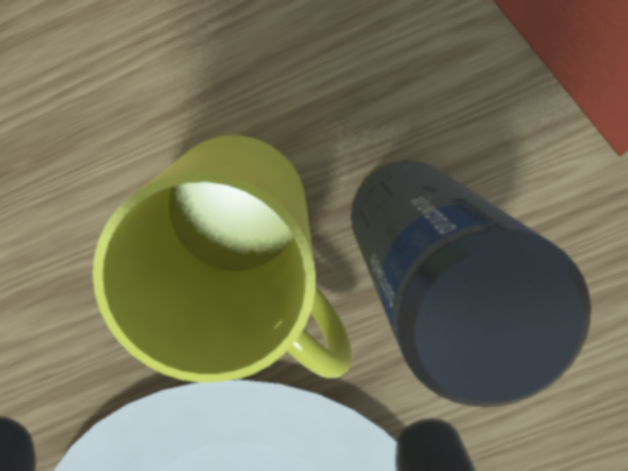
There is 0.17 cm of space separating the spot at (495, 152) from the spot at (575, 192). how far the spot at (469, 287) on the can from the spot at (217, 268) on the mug approximately 15.9 cm
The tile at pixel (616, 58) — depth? approximately 27.1 cm
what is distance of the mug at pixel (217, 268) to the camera approximately 28.7 cm
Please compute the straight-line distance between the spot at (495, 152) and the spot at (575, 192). Roughly 4.5 cm. The 0.17 cm figure must have the wrong number or unit.
